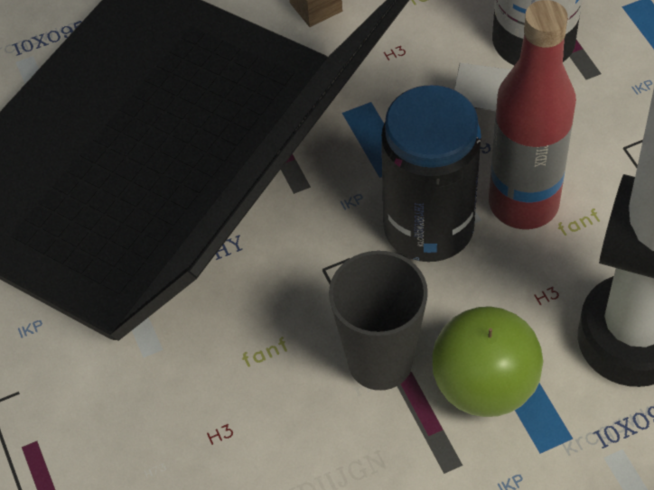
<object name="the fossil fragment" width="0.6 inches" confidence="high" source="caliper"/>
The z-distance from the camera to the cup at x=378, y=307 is 44.3 inches.
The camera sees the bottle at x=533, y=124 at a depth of 42.9 inches.
